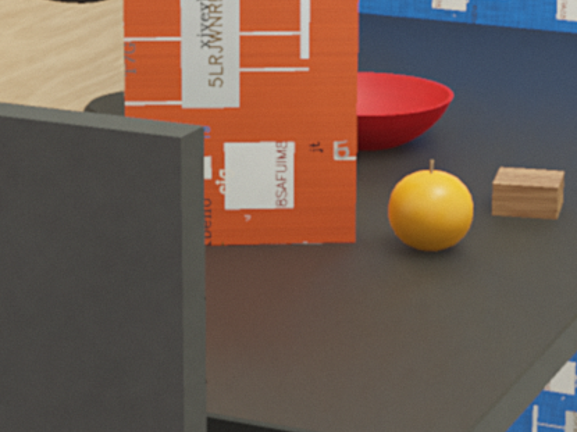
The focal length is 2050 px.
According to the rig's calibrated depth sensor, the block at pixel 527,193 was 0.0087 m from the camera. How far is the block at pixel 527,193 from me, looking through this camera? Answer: 0.0087 m can't be right. It looks like about 1.63 m.
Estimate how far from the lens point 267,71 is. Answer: Approximately 1.53 m.
